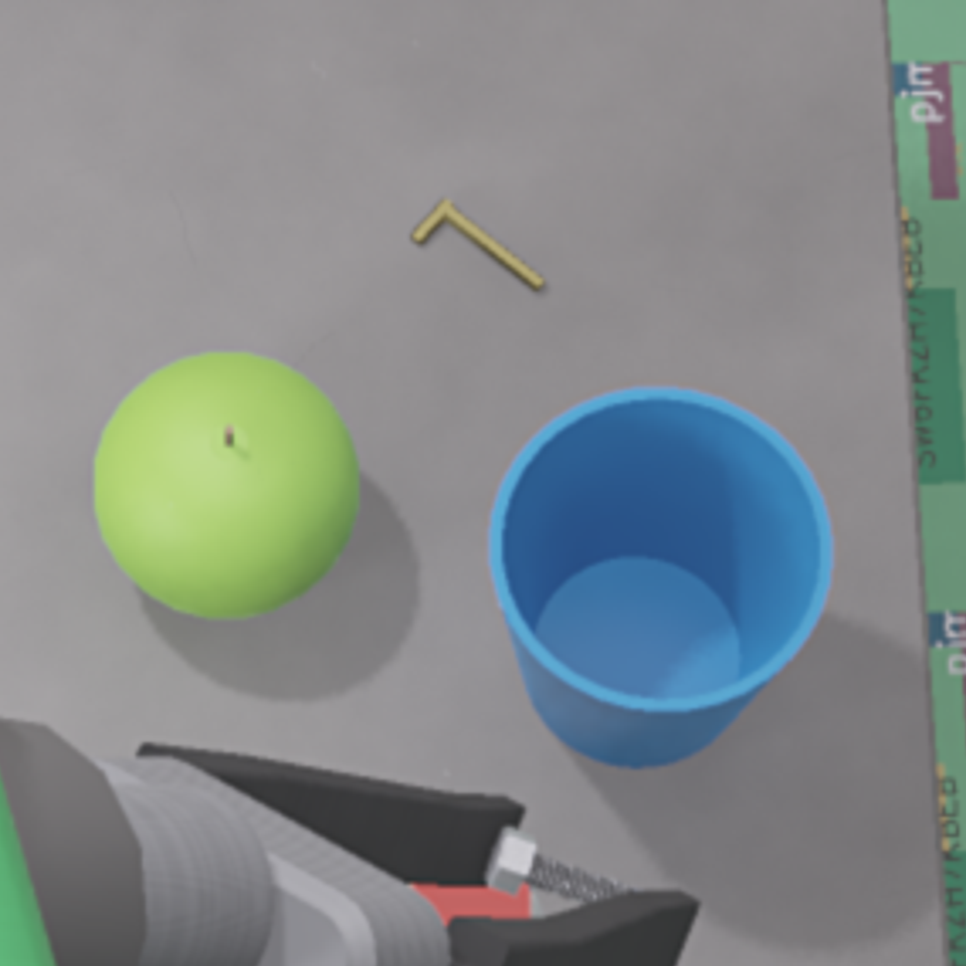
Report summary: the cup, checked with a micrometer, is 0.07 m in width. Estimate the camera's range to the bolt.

1.17 m.

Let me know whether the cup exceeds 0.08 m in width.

No.

